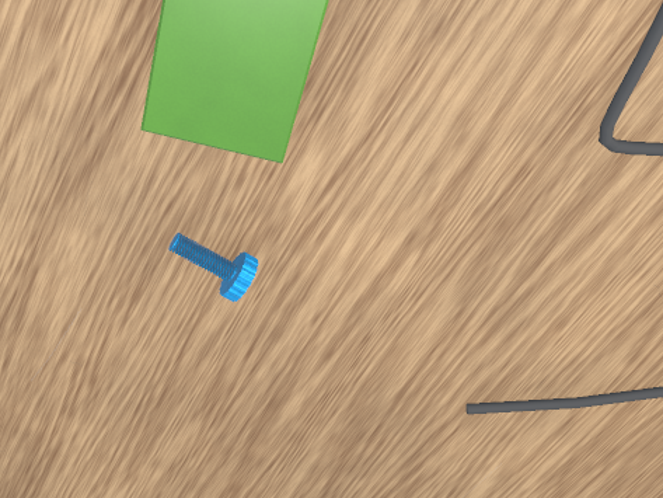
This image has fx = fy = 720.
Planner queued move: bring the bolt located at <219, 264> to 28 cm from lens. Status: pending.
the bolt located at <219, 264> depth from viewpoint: 27.3 cm
